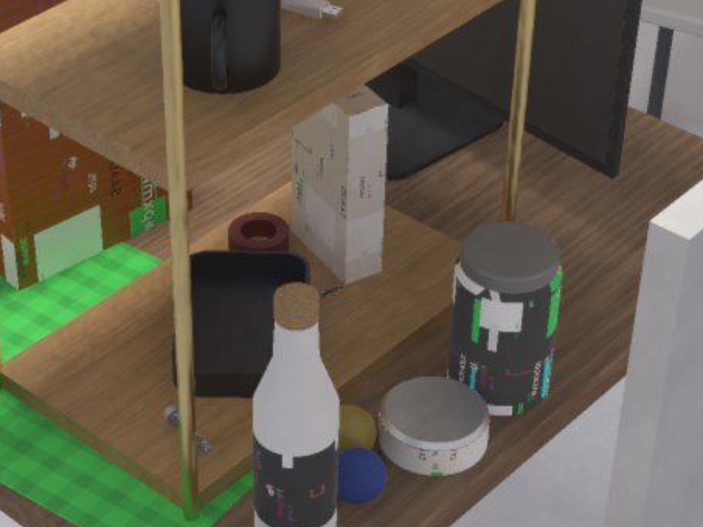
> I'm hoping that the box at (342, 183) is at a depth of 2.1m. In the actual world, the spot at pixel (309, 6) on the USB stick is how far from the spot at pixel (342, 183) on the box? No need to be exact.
0.2m
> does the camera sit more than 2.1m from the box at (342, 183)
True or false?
false
